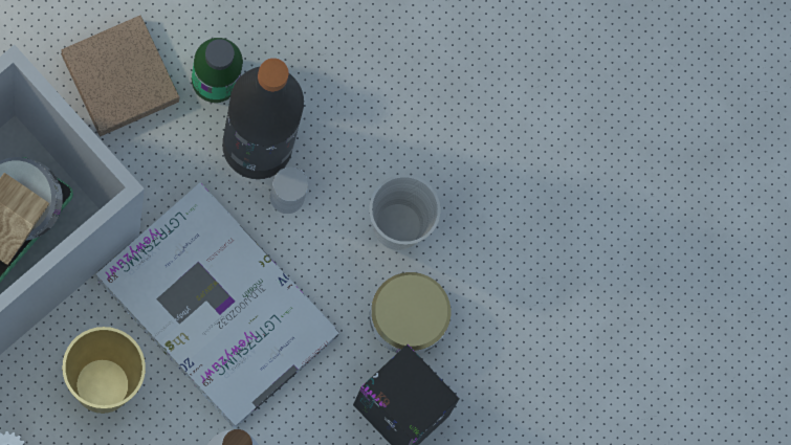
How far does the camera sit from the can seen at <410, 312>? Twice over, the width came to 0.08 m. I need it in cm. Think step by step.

Real size ≈ 8.0 cm (your figure)
Edge pixels: (369, 313), (449, 313)
Apparent size = 449 - 369 = 80 px
Focal length ≈ 3860 px
Depth = focal length * real size / apparent size = 3860 * 8.0 / 80 = 386.0 cm
